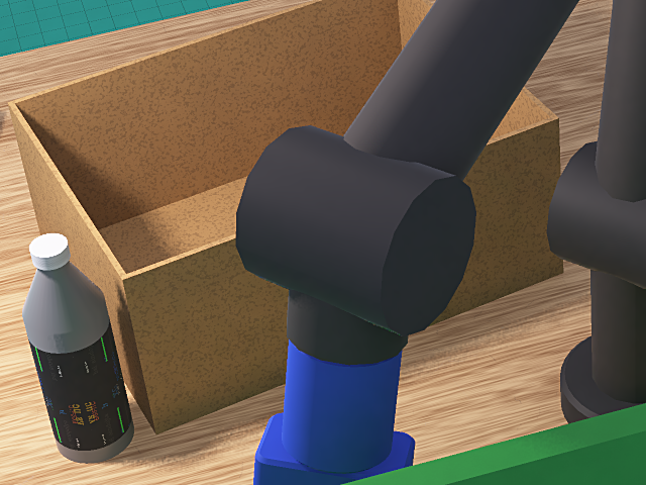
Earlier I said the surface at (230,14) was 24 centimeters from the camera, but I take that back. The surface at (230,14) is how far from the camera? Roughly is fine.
Approximately 210 centimeters
